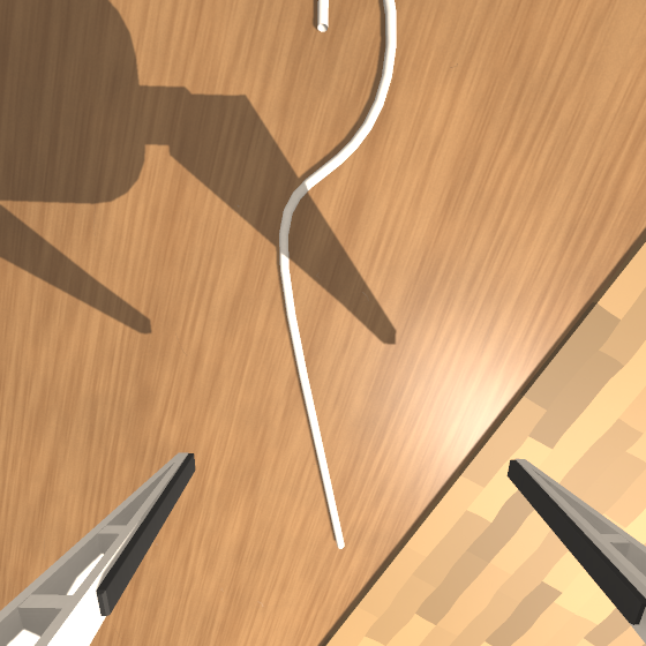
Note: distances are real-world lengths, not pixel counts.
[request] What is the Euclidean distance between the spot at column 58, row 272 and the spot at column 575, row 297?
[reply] The distance is about 218 mm.
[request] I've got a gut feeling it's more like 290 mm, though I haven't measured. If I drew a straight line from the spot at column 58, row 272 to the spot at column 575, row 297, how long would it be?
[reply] I'd say 218 mm.
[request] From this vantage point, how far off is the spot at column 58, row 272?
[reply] 125 mm, roughly.
